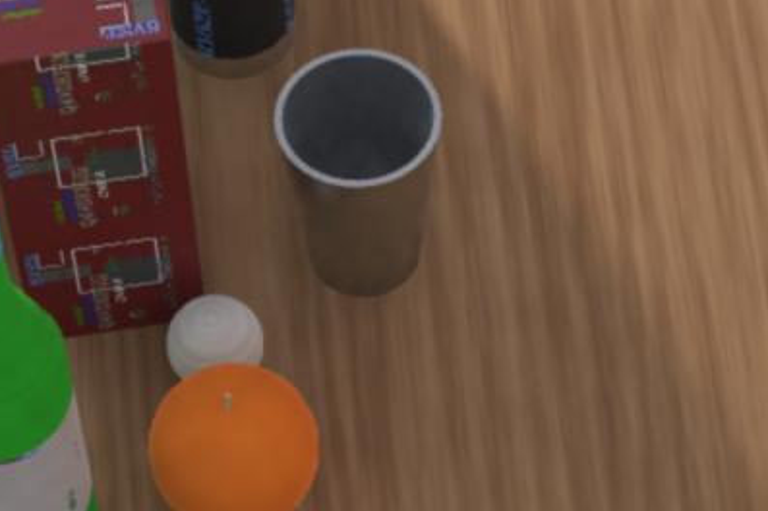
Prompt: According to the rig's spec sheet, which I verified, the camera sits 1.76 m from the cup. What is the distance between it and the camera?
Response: 1.76 m.

